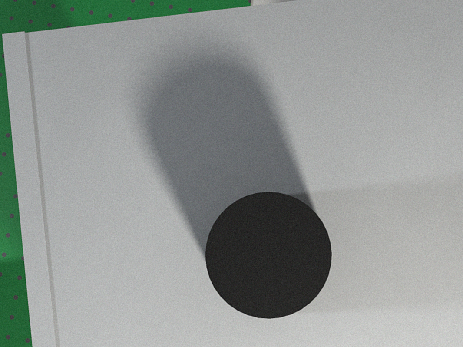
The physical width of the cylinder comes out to 1.8 inches.
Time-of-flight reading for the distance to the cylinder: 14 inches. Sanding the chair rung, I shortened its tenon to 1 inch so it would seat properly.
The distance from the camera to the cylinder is 14 inches.
